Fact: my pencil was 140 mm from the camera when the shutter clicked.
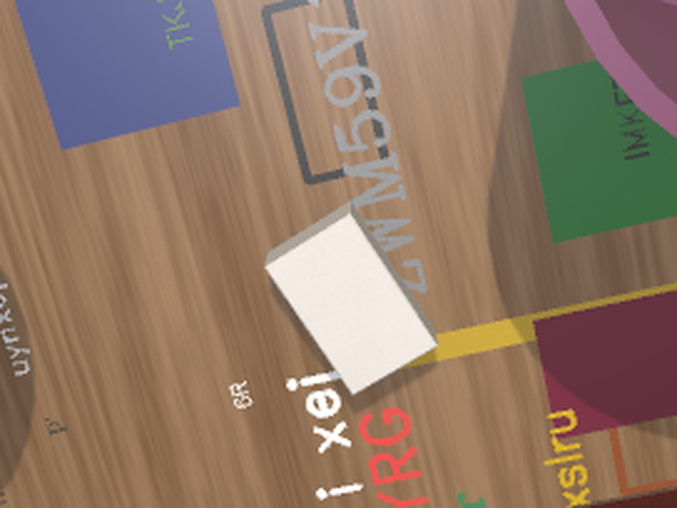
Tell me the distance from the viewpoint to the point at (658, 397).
The depth is 242 mm.
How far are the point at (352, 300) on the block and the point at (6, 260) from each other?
approx 70 mm
